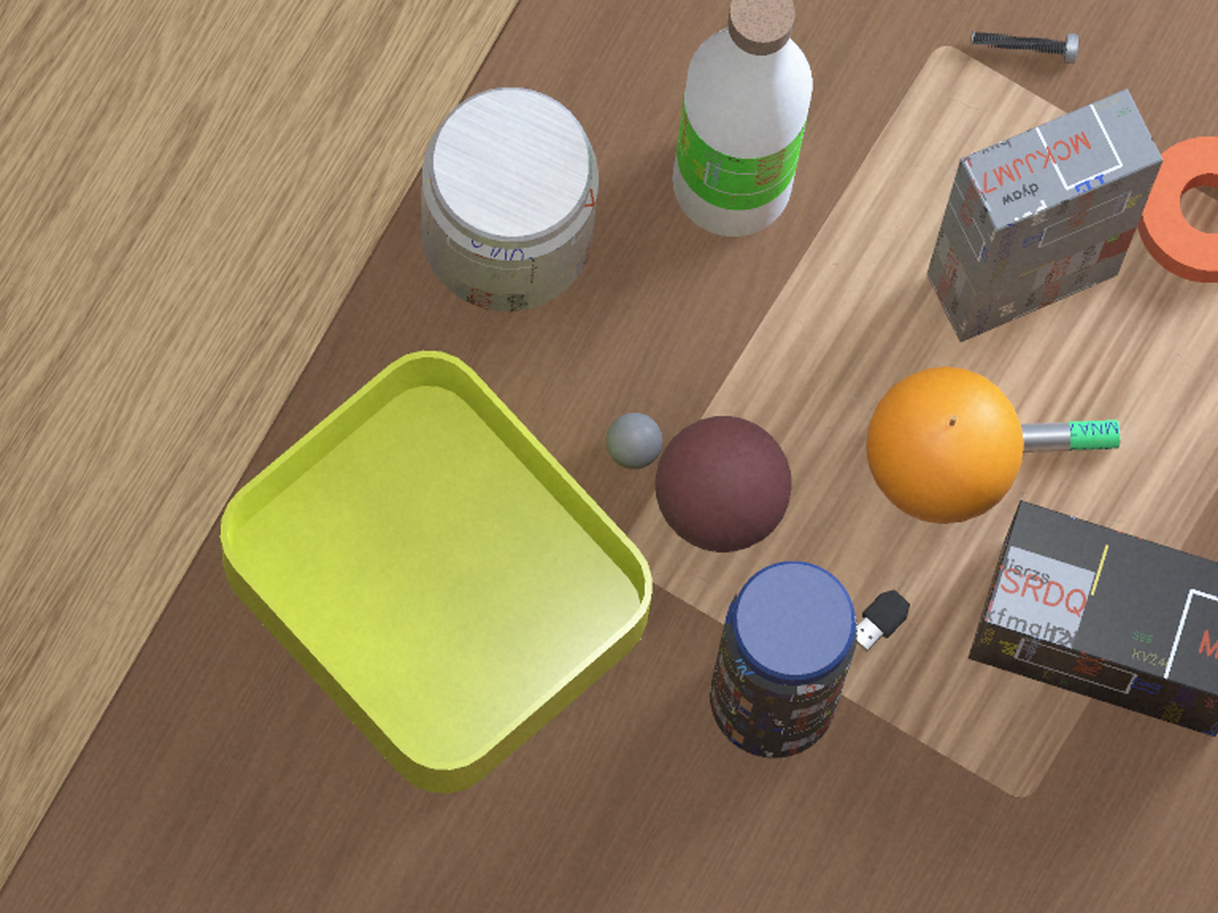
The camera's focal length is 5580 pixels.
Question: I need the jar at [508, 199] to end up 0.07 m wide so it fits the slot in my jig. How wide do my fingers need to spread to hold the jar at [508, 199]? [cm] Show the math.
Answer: Distance ~ 268.0 cm
Opposite edges: (423, 196), (596, 202)
Span in pixels = sqrt((596 - 423)**2 + (202 - 196)**2) = 173 px
Physical span = distance * span in pixels / focal length = 268.0 * 173 / 5580 = 8.3 cm
